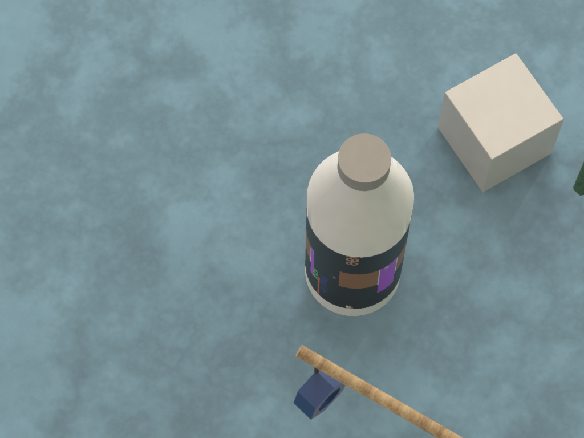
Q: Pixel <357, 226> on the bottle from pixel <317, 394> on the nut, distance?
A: Measured point to point, pixel <357, 226> on the bottle and pixel <317, 394> on the nut are 32 centimetres apart.
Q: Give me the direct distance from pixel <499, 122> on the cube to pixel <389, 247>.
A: The direct distance between pixel <499, 122> on the cube and pixel <389, 247> works out to 14.7 centimetres.
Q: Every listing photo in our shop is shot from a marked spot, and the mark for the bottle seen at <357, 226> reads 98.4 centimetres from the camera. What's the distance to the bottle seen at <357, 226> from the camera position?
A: Seen from the camera, the bottle seen at <357, 226> lies at a depth of 98.4 centimetres.
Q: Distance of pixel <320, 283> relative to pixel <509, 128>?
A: The Euclidean distance from pixel <509, 128> to pixel <320, 283> measures 16.1 centimetres.
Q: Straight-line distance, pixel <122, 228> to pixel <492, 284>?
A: Between pixel <122, 228> and pixel <492, 284>, the distance is 25 centimetres.
